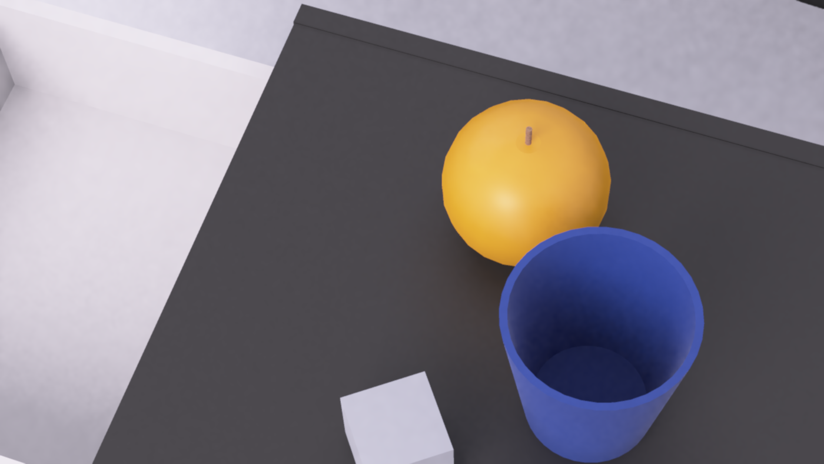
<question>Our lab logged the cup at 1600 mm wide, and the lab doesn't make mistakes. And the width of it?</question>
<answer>I think there's been a mix-up: it looks like 73 mm, not 1600 mm.</answer>
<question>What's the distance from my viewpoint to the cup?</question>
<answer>730 mm.</answer>
